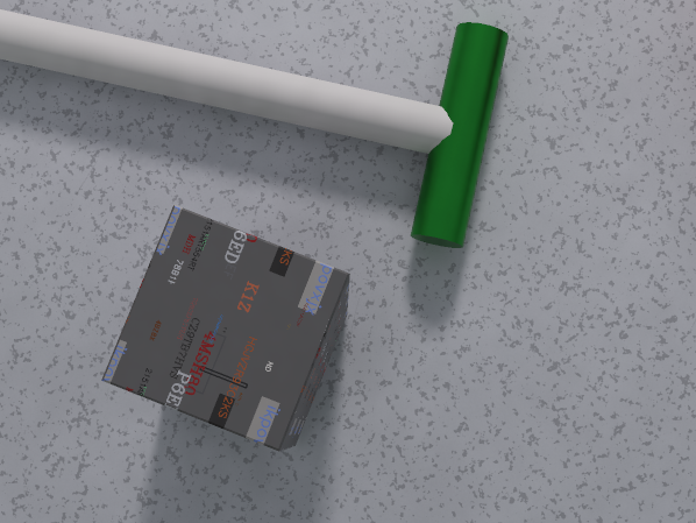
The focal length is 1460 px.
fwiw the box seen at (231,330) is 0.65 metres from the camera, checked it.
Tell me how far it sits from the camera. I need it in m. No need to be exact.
The camera is separated from the box seen at (231,330) by 0.65 metres.
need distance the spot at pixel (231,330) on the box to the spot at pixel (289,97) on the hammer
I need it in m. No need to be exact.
The direct distance between the spot at pixel (231,330) on the box and the spot at pixel (289,97) on the hammer works out to 0.26 metres.
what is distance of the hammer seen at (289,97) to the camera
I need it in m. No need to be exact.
The range from the camera to the hammer seen at (289,97) is 0.88 metres.
